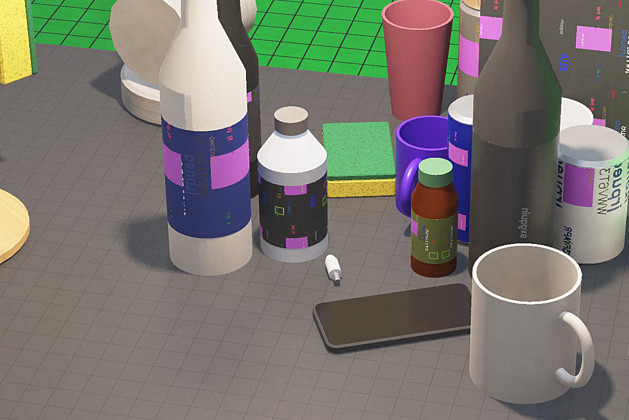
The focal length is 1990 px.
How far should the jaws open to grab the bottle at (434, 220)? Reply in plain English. 0.04 metres, roughly.
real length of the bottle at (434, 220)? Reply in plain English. Around 0.11 metres, longest side.
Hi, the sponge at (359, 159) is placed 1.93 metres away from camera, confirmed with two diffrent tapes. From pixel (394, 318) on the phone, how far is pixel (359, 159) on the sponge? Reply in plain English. Straight line: 0.24 metres.
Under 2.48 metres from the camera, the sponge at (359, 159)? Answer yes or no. Yes
